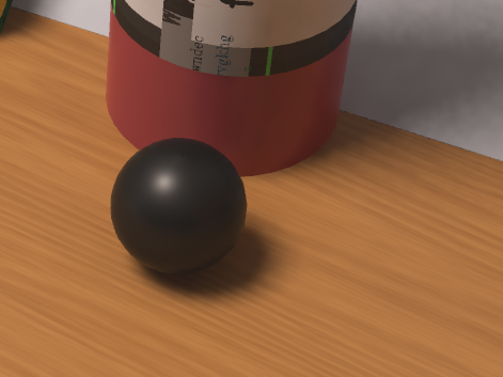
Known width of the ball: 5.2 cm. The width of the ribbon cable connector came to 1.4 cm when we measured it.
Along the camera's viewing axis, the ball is 73.8 cm out.
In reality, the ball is 5.2 cm wide.
